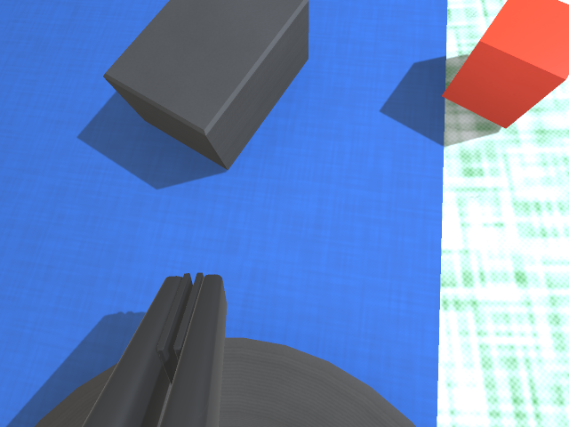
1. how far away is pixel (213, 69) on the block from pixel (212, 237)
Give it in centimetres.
7.1 centimeters.
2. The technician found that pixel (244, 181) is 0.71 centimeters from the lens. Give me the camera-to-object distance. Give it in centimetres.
That 0.71 centimeters doesn't fit this picture. I'd estimate 14 centimeters.
